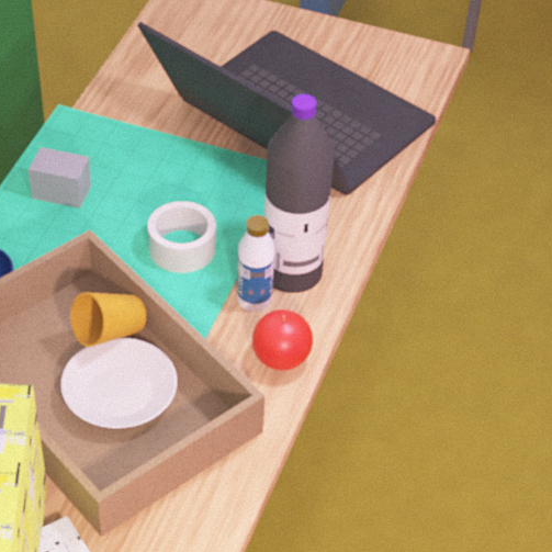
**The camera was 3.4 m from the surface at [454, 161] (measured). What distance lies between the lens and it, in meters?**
3.4 m

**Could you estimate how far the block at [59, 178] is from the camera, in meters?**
2.06 m

